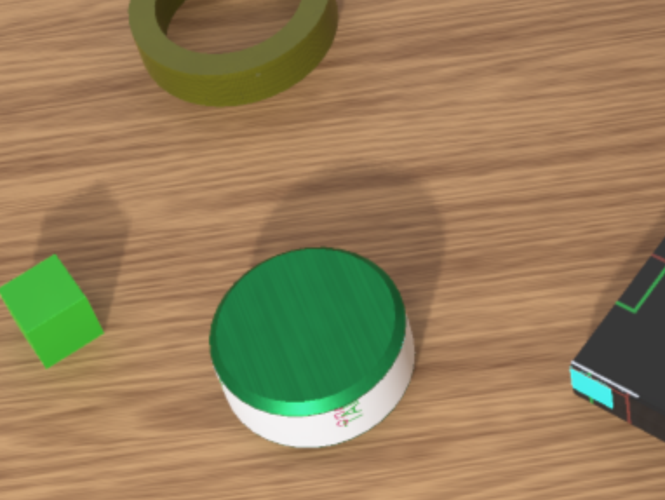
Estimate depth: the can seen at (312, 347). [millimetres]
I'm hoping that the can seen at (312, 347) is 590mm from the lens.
764mm
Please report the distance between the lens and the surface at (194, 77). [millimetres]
883mm
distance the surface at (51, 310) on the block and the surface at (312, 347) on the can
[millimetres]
123mm
